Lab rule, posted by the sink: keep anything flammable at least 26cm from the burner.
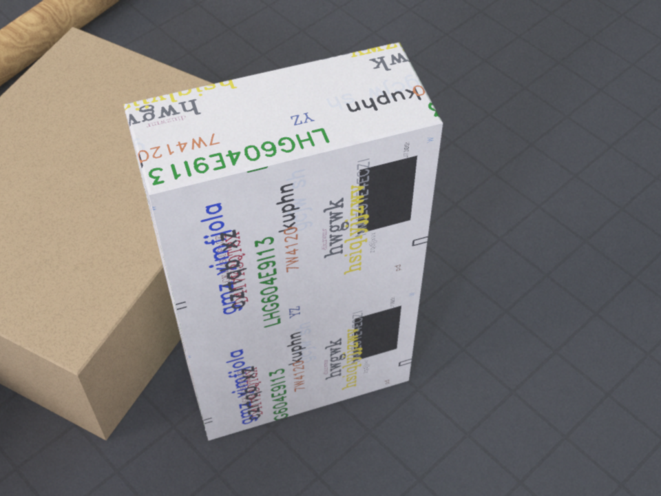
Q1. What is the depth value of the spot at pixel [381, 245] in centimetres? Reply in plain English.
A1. Maybe 35.9 centimeters.

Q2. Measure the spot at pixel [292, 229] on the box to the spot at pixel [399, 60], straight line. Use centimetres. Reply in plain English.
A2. Roughly 6.8 centimeters.

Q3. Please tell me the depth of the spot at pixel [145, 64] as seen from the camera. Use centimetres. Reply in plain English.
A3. Depth: 49.3 centimeters.

